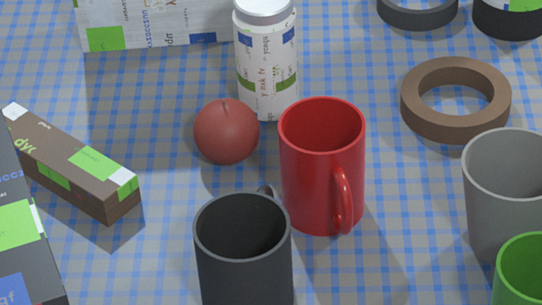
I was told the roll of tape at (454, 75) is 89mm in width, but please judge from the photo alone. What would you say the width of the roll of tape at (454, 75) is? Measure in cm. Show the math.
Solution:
Distance ≈ 113.4 cm
Opposite edges: (400, 100), (511, 100)
Apparent size = 511 - 400 = 111 px
Focal length ≈ 1140 px
Physical size = distance * apparent size / focal length = 113.4 * 111 / 1140 = 11.0 cm
